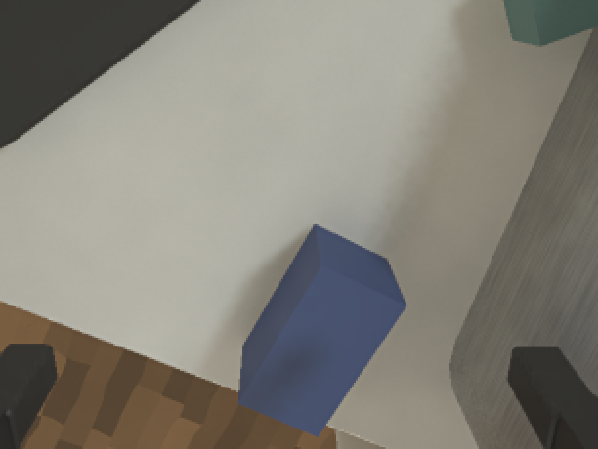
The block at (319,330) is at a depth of 17 cm.
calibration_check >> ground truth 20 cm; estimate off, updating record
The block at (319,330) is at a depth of 20 cm.
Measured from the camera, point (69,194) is 21 cm away.
